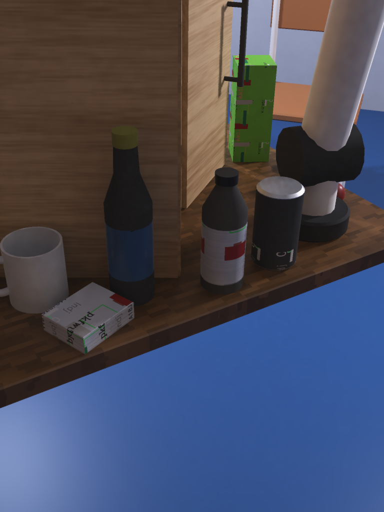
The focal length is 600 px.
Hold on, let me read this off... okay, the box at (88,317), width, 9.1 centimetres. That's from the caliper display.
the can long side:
13.3 centimetres
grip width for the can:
6.5 centimetres
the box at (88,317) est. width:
9.1 centimetres
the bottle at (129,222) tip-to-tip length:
22.6 centimetres
